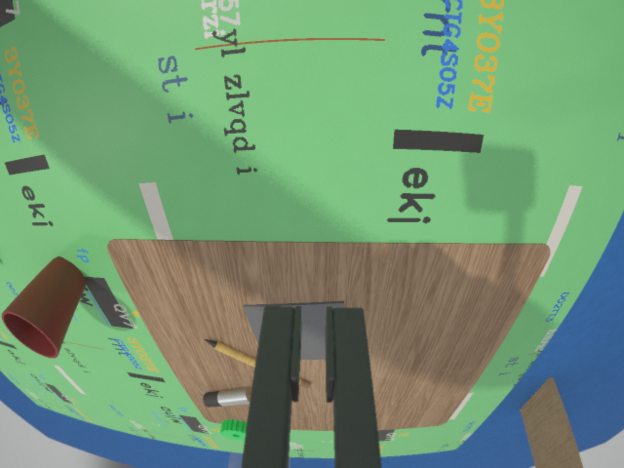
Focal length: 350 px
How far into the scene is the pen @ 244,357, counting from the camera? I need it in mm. It's about 344 mm away.
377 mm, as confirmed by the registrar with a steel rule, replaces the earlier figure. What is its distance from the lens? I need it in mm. That's 377 mm.
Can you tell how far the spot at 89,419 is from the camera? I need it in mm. 664 mm from the camera.
